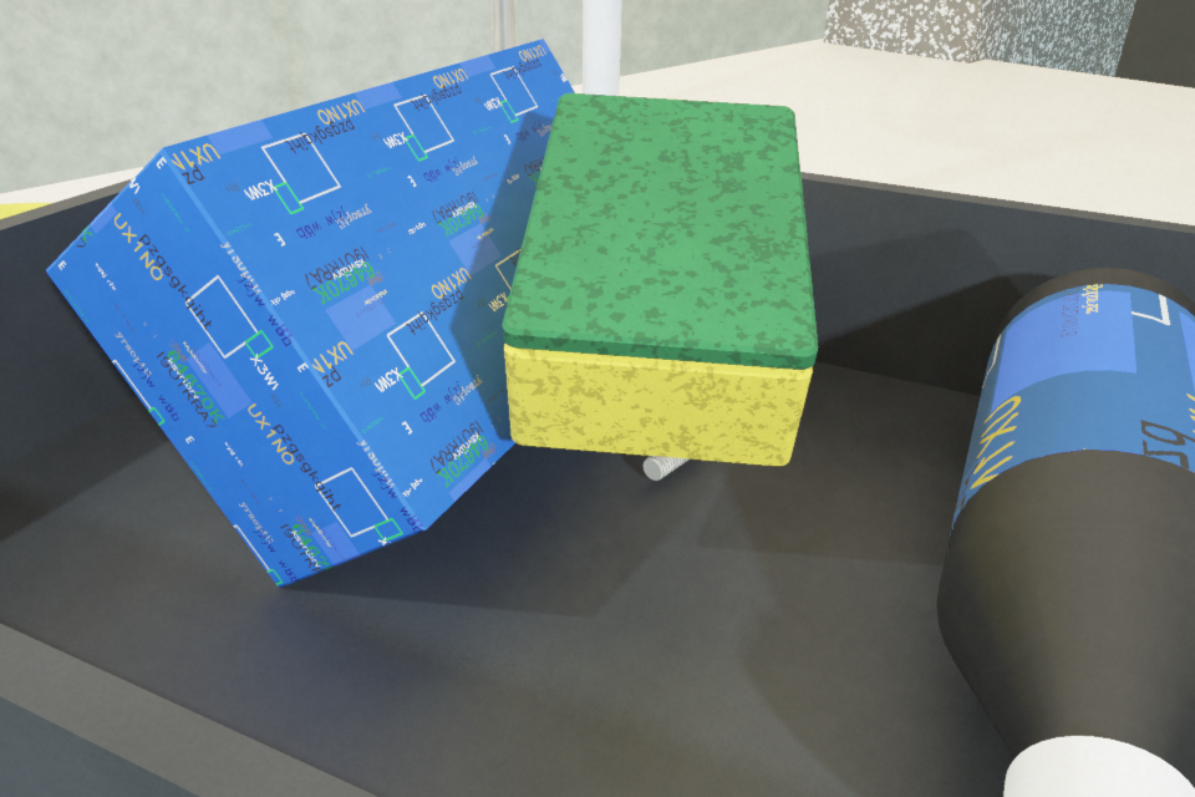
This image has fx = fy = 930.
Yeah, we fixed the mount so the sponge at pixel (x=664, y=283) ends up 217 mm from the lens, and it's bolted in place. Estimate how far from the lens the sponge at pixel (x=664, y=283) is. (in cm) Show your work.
Depth = 21.7 cm (from the question)
So the depth is 21.7 cm.
